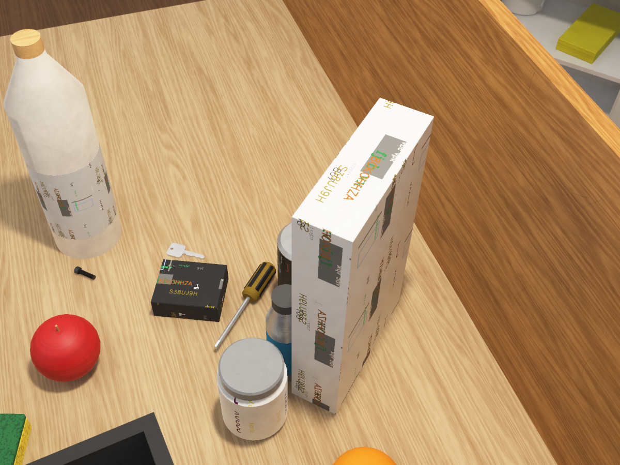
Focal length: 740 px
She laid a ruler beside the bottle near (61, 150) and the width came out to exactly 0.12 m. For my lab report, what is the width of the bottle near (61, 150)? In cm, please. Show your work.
Actual span ≈ 12.0 cm (from the question)
There's nothing to calculate: the width is 12.0 cm.
